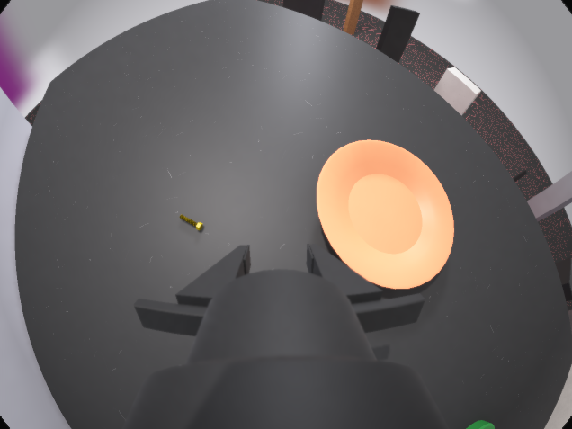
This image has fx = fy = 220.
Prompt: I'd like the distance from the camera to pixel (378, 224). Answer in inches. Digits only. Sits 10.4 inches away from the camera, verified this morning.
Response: 10.4

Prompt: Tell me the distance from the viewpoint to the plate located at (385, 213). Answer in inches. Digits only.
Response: 10.7

